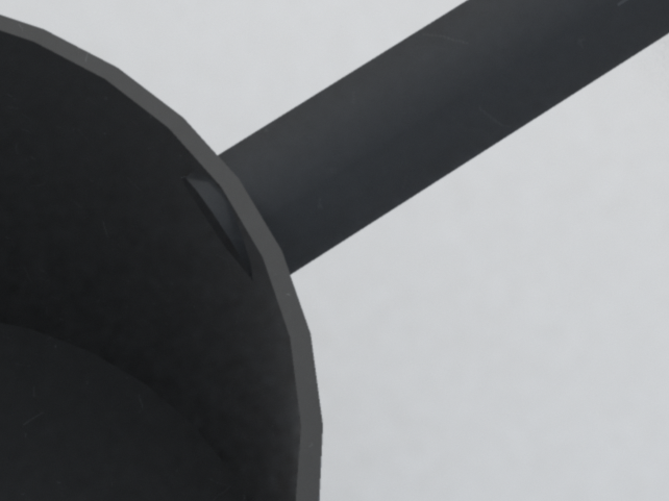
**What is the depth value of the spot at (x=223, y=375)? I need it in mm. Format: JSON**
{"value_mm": 307}

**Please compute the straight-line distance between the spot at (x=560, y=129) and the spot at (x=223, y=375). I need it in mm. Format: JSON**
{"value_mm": 118}

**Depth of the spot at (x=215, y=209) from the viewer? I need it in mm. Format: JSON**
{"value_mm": 259}

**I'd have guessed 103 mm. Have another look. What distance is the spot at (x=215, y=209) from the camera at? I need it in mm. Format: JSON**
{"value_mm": 259}

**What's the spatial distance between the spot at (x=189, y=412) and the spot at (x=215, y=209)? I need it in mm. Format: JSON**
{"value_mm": 88}

